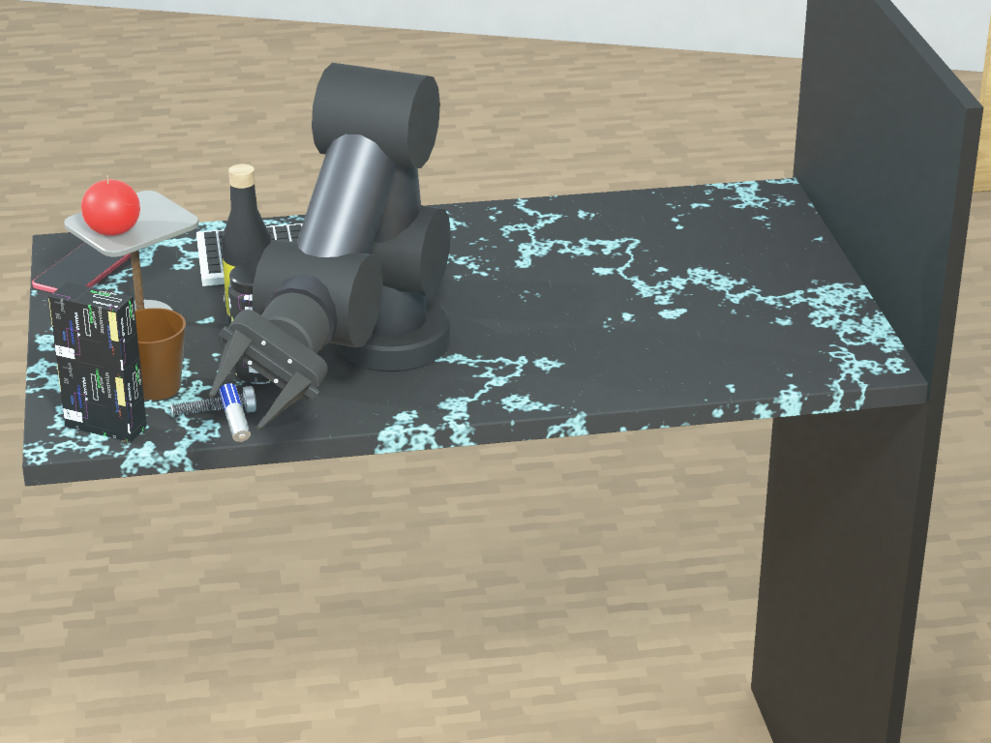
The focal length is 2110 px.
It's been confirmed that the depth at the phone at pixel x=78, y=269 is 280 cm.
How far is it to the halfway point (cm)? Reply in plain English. That comes to 140 cm.
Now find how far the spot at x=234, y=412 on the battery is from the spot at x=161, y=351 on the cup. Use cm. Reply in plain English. I get 34 cm.
